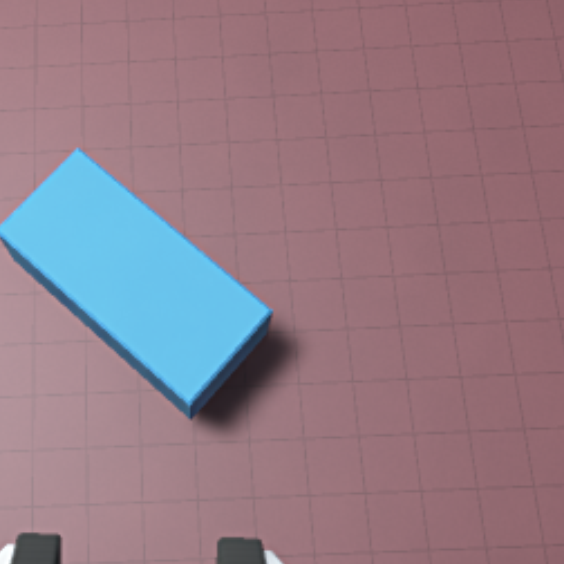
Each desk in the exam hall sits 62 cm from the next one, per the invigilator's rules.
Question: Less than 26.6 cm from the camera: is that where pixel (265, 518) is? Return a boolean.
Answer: True

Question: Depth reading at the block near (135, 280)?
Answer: Its depth is about 16.9 cm.

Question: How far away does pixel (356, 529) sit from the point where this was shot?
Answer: 18 cm from the camera.

